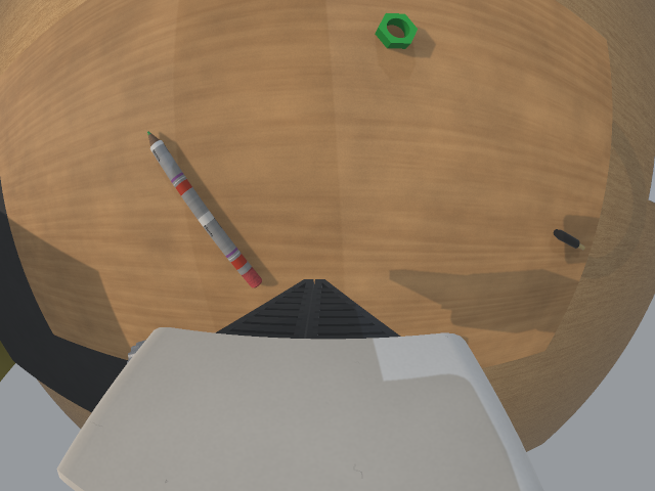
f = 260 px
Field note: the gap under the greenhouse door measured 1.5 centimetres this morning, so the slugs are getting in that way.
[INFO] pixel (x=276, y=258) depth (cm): 16.1
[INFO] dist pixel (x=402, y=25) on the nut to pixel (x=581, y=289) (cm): 204.8
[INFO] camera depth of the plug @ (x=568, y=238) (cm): 15.1
